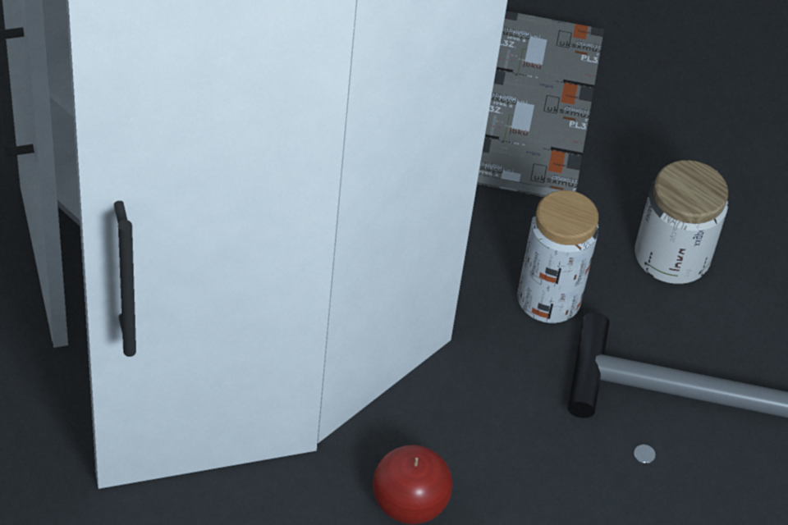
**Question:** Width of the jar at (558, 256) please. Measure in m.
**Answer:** 0.06 m

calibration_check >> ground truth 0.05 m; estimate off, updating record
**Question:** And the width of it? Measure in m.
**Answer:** 0.05 m

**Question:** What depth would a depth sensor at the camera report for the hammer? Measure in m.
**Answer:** 1.66 m

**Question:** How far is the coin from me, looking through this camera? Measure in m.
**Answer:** 1.63 m

